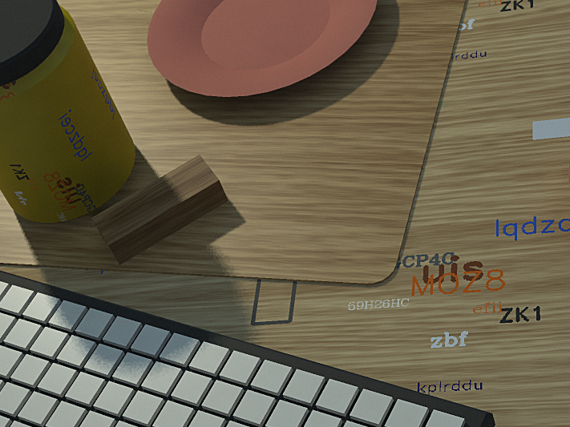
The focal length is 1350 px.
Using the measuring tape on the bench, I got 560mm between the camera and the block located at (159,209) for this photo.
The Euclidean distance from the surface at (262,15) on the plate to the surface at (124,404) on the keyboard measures 223mm.
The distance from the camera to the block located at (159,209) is 560mm.
